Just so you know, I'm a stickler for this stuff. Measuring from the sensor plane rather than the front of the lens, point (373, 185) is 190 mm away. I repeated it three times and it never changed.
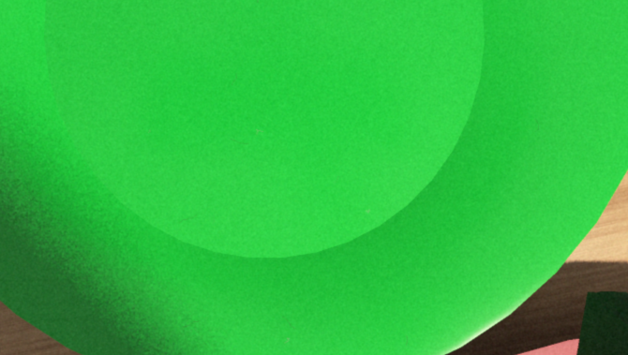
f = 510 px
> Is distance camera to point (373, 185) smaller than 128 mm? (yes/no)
no
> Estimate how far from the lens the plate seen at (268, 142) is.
182 mm
